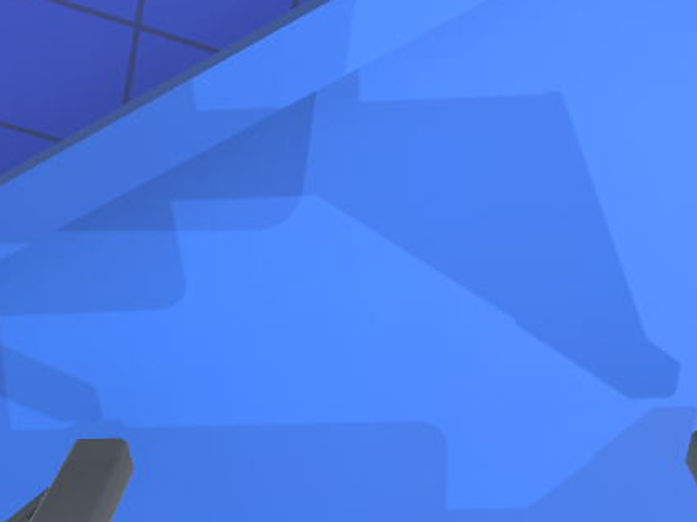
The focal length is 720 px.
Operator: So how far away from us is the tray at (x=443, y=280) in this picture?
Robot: Approx. 102 mm
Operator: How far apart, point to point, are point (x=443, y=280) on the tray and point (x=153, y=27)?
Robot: Approx. 50 mm
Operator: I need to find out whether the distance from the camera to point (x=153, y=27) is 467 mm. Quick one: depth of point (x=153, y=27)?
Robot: Approx. 91 mm
